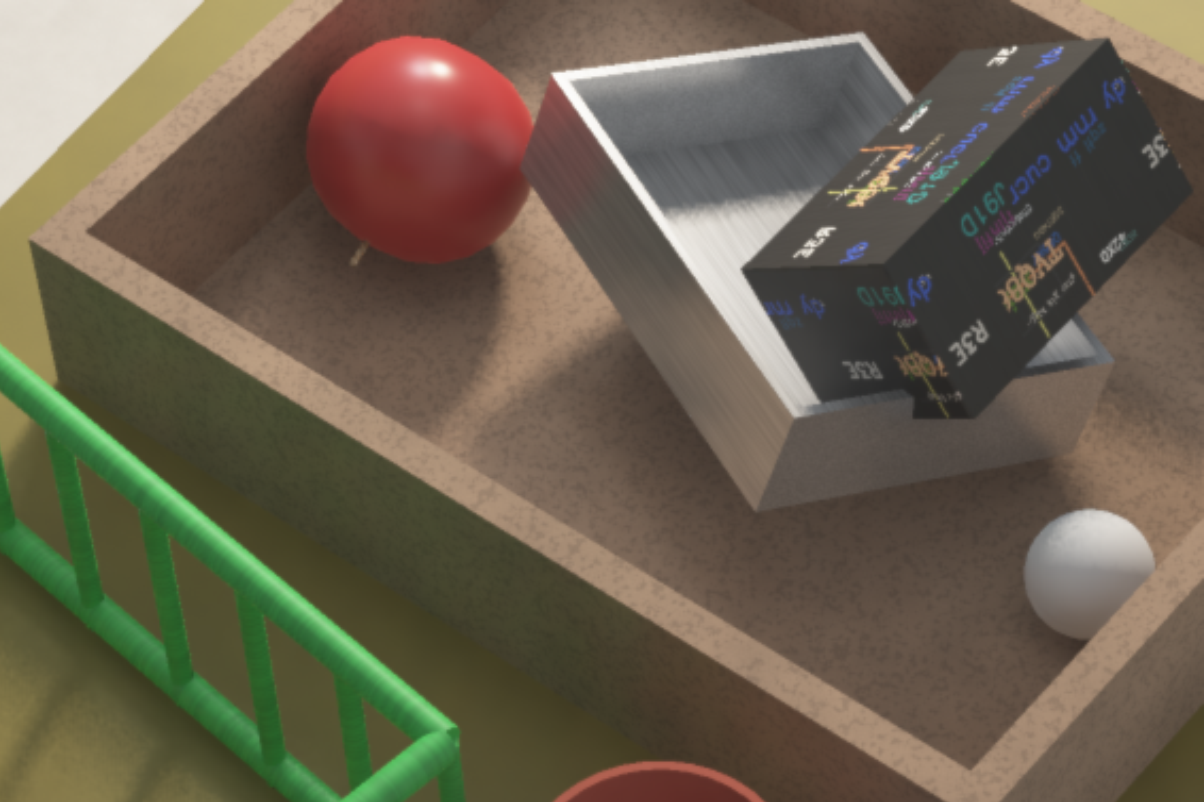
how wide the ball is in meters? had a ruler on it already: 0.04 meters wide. The answer is 0.04 meters.
